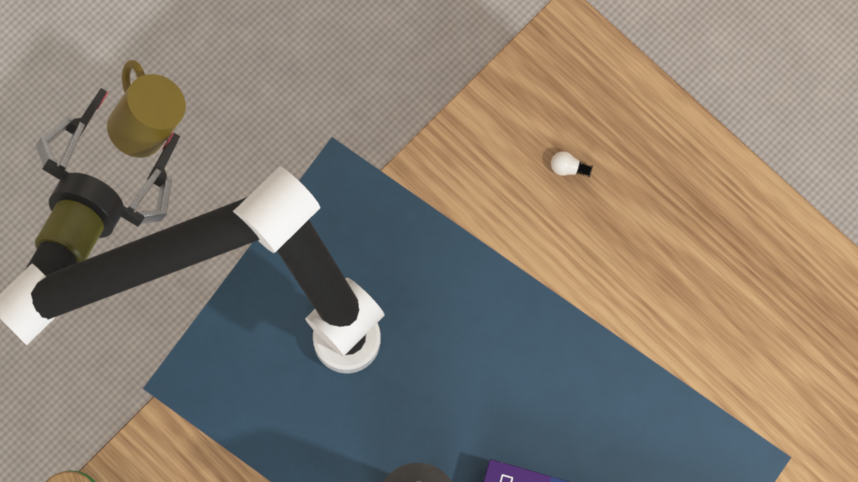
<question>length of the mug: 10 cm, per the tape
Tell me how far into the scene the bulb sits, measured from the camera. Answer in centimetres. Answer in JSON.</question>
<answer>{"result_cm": 273}</answer>
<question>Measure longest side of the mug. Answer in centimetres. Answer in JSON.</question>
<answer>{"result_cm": 10}</answer>
